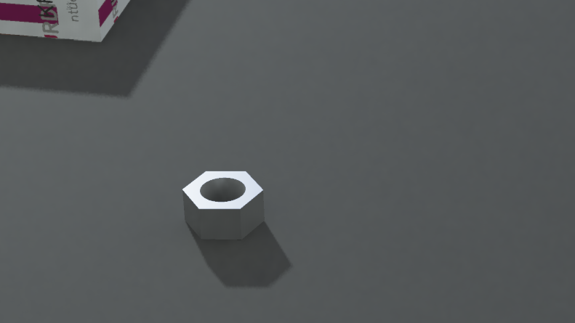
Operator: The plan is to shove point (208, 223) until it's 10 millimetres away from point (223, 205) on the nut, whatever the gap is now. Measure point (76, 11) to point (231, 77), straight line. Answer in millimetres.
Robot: Approx. 79 millimetres
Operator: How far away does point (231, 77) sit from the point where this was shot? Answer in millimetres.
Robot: Approx. 705 millimetres
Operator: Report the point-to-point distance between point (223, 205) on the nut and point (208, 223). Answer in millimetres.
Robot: Approx. 9 millimetres
